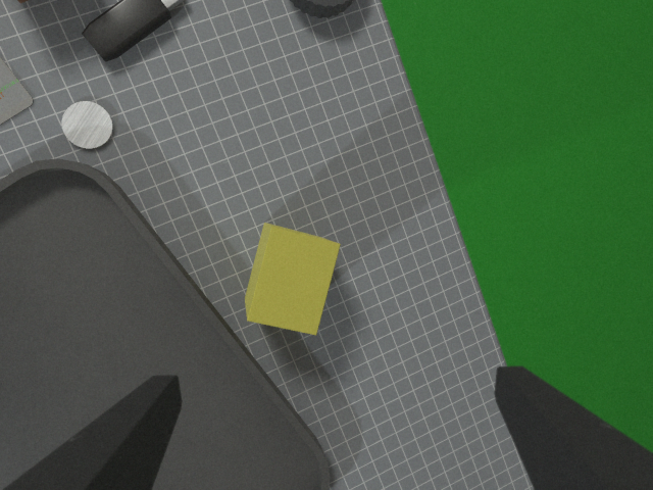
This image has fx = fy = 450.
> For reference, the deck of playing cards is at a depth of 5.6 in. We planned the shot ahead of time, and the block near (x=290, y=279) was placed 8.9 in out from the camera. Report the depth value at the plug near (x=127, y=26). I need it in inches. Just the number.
9.6
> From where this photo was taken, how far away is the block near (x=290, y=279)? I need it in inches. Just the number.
8.9
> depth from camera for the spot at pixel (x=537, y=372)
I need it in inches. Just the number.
52.9
